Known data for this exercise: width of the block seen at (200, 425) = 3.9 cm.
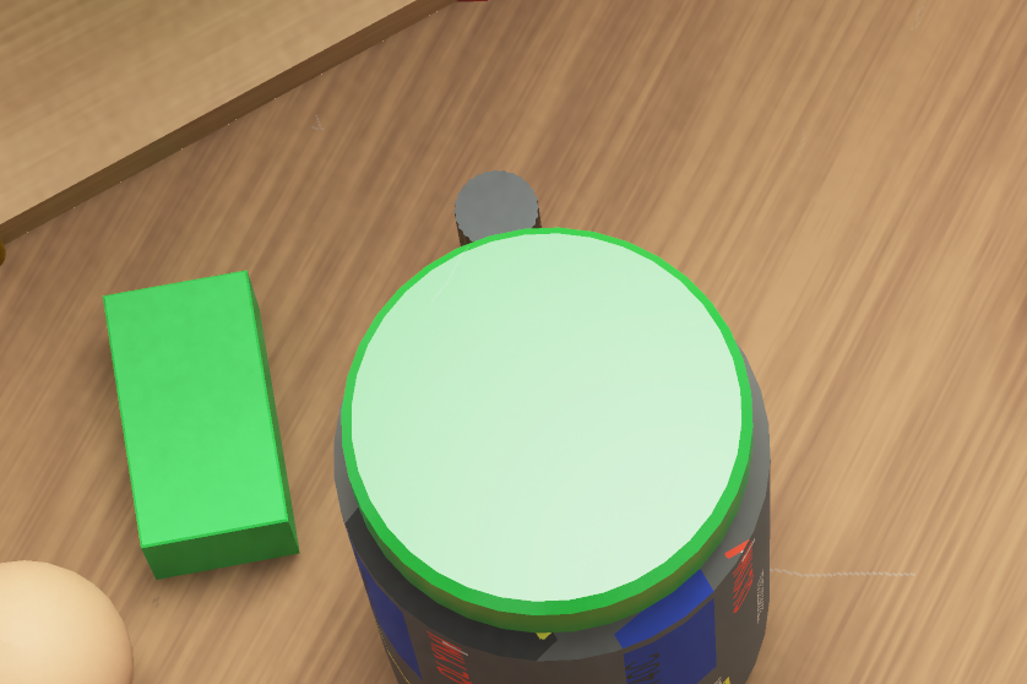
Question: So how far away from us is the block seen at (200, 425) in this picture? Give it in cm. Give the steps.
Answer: Real size = 3.9 cm (from the question)
Endpoints: (124, 437), (276, 412)
Size in pixels = √((276 - 124)² + (437 - 412)²) = 154 px
Focal length ≈ 3950 px
Distance from the camera = focal length × real size / size in pixels = 3950 × 3.9 / 154 = 100.0 cm
